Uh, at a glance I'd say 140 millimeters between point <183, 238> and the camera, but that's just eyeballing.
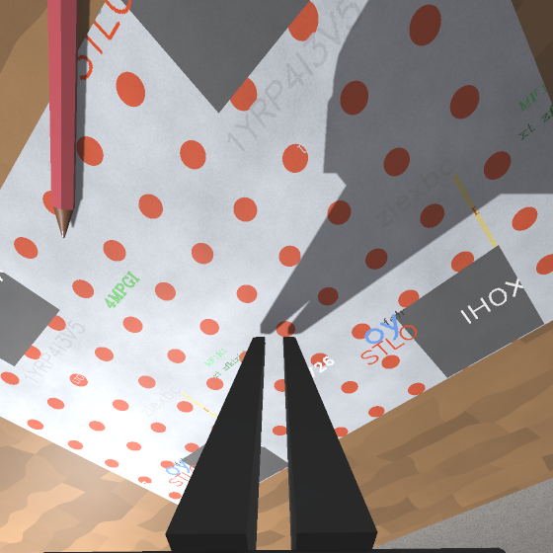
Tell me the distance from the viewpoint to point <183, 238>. 112 millimeters
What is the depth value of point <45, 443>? 173 millimeters
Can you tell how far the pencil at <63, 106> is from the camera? 86 millimeters
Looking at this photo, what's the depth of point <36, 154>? 98 millimeters
